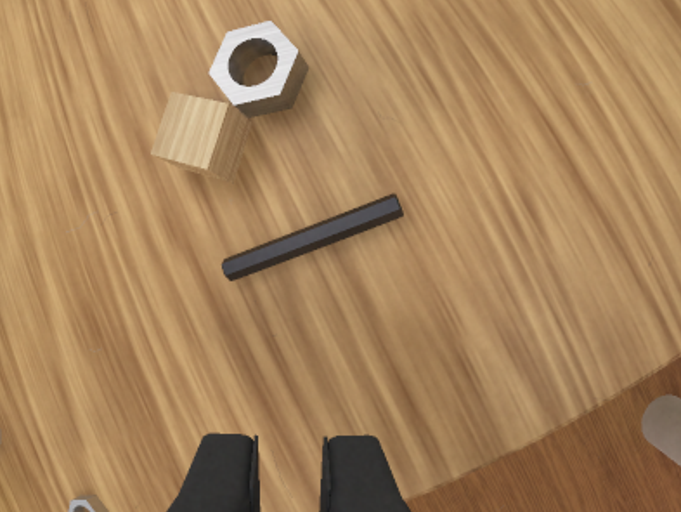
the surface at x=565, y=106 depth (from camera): 19.8 cm
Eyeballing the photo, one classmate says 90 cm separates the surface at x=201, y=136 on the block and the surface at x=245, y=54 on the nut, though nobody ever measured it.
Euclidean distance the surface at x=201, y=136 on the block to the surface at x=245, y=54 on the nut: 4.3 cm
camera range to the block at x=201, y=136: 19.8 cm
